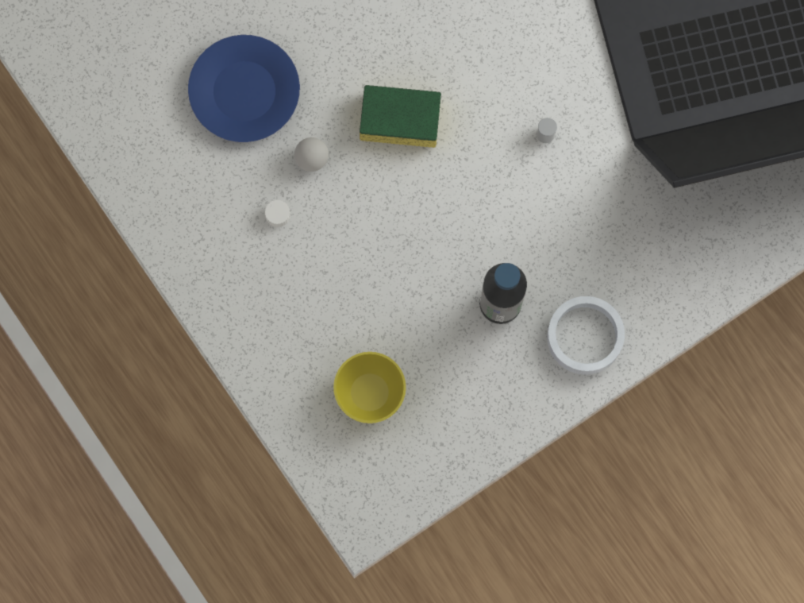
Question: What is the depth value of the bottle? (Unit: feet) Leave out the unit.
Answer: 10.2

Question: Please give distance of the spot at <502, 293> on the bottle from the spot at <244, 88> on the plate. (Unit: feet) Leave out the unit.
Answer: 1.5

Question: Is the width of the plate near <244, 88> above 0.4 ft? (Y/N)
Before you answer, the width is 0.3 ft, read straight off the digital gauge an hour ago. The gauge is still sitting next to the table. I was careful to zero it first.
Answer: N.

